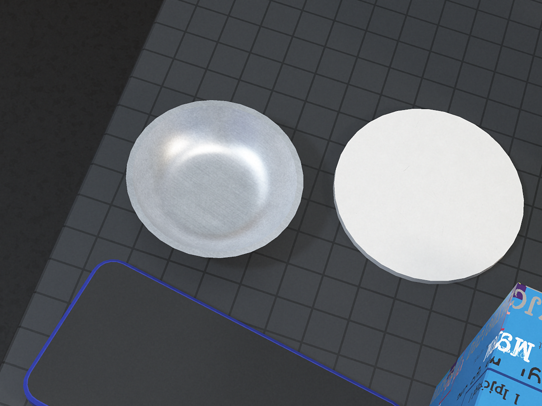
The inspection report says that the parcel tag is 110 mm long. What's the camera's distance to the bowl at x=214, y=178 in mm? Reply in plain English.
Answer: The camera is 537 mm from the bowl at x=214, y=178.
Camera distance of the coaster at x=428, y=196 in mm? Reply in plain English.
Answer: Depth: 544 mm.
